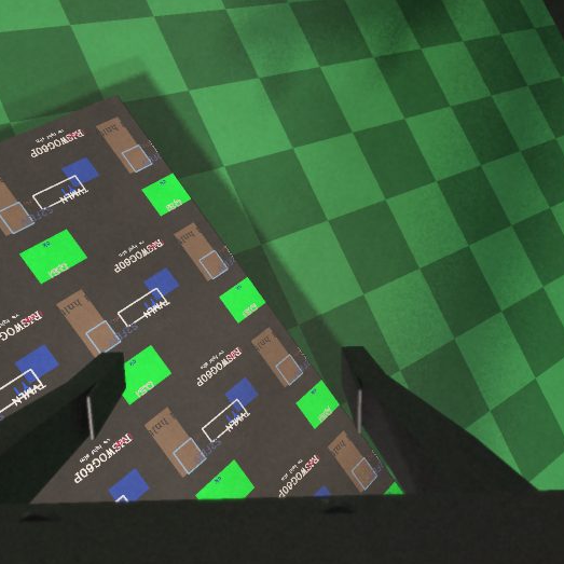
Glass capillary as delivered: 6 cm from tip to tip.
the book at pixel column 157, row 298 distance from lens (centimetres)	26
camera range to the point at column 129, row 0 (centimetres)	33
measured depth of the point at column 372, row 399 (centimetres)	11
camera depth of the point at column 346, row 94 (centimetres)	38
